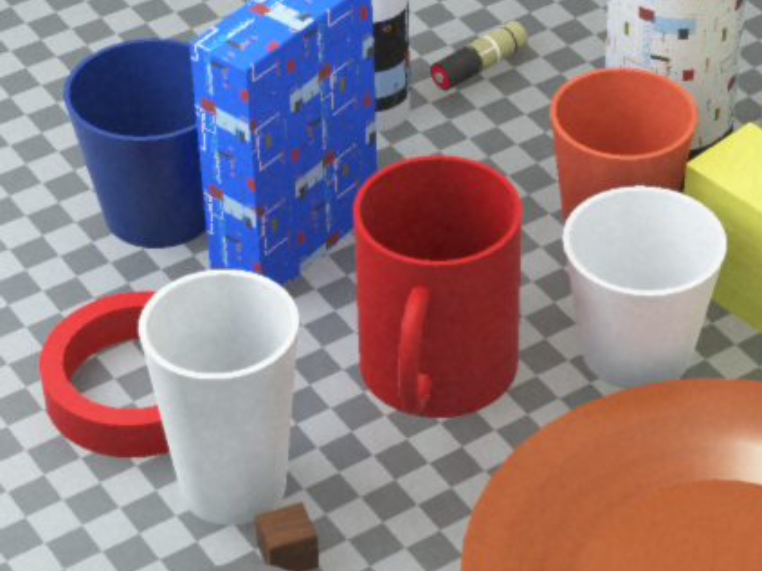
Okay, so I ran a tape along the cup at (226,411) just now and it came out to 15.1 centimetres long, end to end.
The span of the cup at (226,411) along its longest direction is 15.1 centimetres.
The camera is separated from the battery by 175.5 centimetres.
